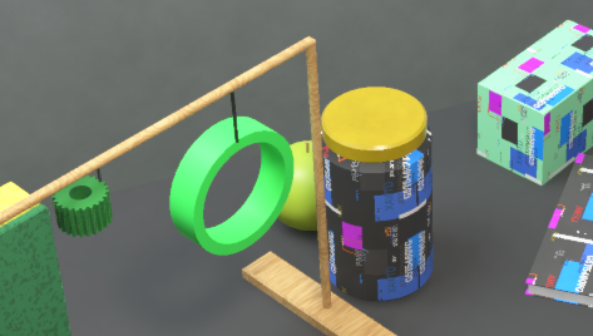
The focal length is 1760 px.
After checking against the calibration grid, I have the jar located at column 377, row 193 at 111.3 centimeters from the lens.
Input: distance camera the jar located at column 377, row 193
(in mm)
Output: 1113 mm
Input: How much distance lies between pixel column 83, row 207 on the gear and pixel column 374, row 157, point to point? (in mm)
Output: 229 mm
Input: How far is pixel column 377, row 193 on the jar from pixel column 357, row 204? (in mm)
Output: 17 mm
